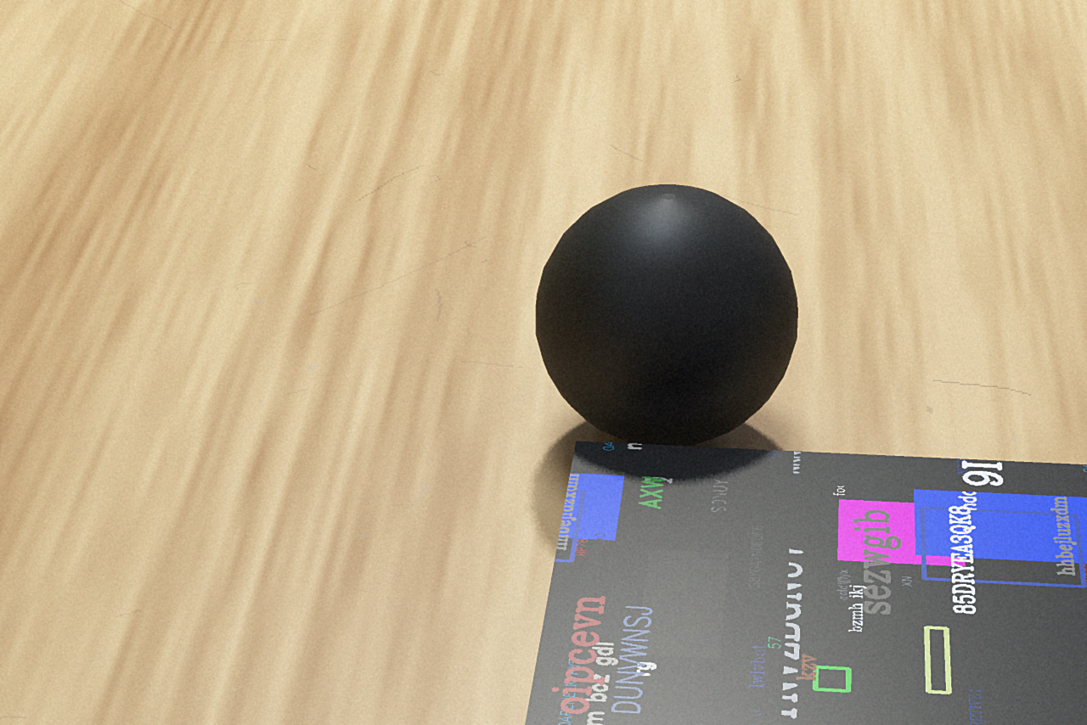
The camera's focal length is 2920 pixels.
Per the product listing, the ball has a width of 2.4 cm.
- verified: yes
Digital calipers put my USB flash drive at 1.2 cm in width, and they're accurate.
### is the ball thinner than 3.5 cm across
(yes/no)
yes

